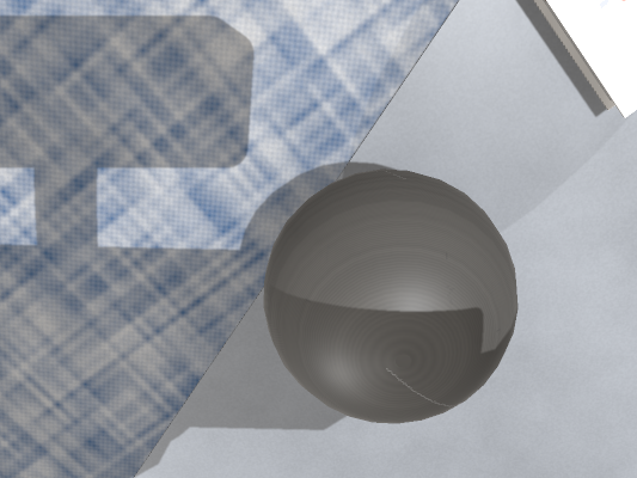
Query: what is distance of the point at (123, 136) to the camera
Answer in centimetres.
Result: 17.1 cm
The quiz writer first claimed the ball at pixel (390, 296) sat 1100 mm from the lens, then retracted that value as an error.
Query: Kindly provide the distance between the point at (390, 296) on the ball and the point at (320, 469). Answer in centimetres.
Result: 10.2 cm
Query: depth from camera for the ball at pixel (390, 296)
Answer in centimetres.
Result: 12.7 cm
